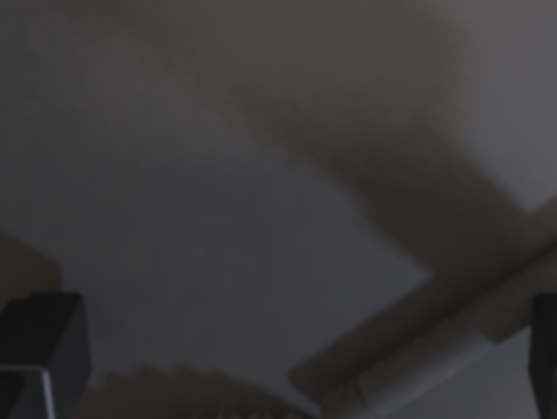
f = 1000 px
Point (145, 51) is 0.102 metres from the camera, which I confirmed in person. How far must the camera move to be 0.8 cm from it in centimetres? 9.4 cm.
